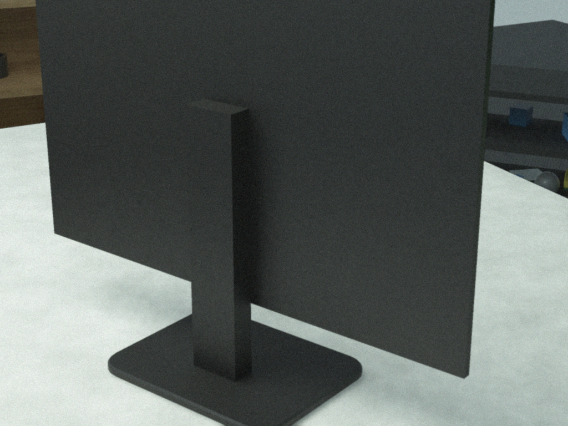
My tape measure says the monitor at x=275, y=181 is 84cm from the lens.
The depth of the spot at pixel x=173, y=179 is 91cm.
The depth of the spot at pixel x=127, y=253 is 97.5cm.
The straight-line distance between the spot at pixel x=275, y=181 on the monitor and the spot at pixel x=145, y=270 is 33cm.
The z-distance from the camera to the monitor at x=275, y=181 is 84cm.
